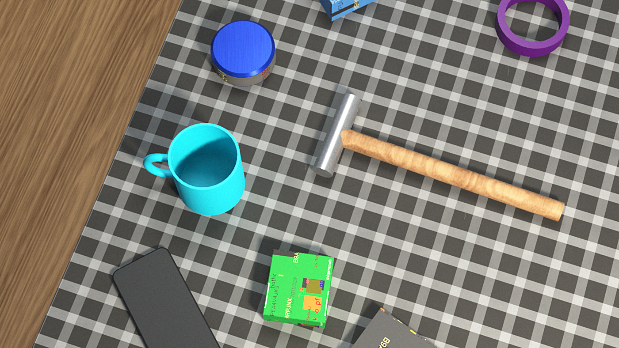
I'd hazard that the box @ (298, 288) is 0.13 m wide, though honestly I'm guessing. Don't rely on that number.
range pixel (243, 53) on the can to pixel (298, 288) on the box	0.32 m
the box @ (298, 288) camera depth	1.29 m
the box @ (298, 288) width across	0.07 m
